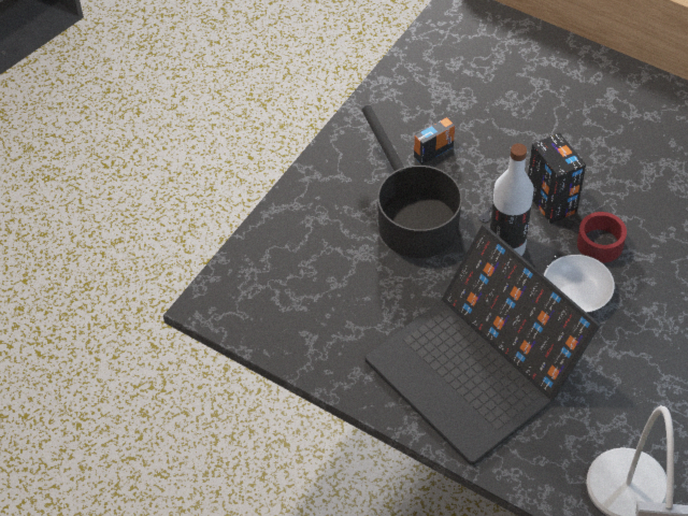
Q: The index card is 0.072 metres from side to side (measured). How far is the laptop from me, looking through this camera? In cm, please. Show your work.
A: Actual span ≈ 34.7 cm
Edges: (424, 417), (548, 279)
Span in the image = sqrt((548 - 424)^2 + (417 - 279)^2) = 186 px
Focal length ≈ 1430 px
Depth = focal length * actual span / span in the image = 1430 * 34.7 / 186 = 266.8 cm
